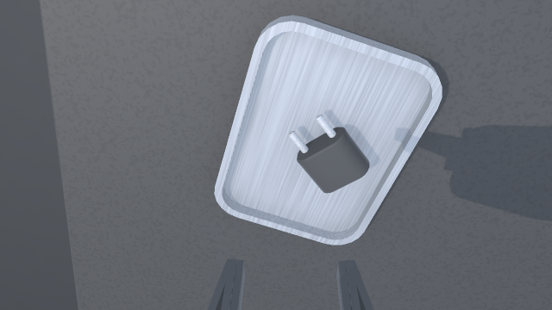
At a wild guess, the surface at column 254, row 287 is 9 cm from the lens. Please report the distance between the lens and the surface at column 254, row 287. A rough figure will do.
~34 cm
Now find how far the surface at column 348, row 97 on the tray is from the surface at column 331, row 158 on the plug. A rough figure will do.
~4 cm
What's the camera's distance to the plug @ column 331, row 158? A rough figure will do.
~24 cm
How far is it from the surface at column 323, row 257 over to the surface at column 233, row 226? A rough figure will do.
~7 cm
